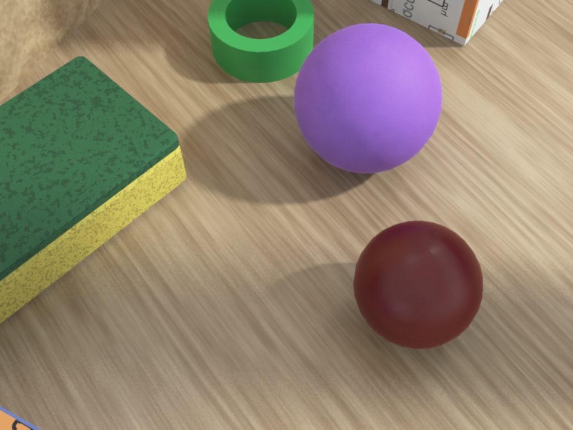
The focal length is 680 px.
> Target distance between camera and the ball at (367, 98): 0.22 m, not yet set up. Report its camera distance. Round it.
about 0.24 m
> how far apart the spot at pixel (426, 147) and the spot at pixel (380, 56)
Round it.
about 0.06 m
